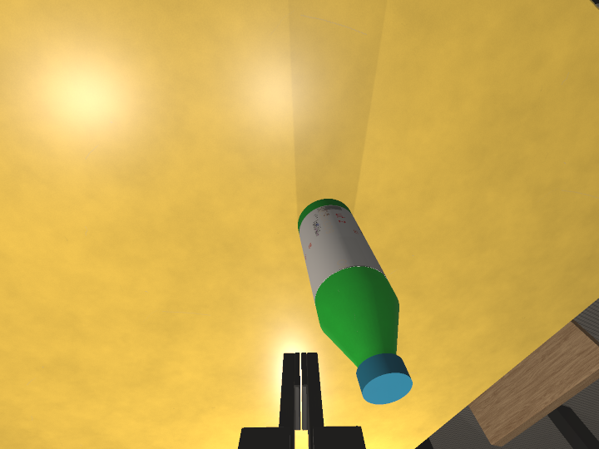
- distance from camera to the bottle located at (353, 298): 217 millimetres
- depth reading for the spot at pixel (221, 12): 245 millimetres
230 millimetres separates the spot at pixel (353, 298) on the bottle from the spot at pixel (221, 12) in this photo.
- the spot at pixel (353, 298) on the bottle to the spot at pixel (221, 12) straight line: 230 millimetres
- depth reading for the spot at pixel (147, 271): 352 millimetres
